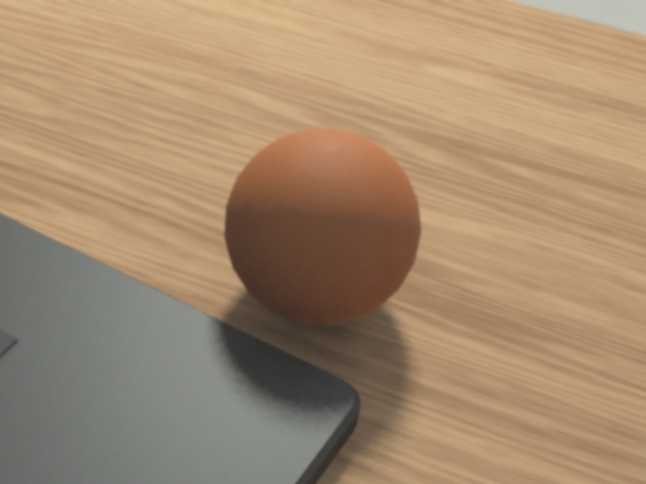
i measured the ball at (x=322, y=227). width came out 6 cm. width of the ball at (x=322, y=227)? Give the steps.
Actual size ≈ 6.0 cm (given)
There's nothing to calculate: the width is 6.0 cm.
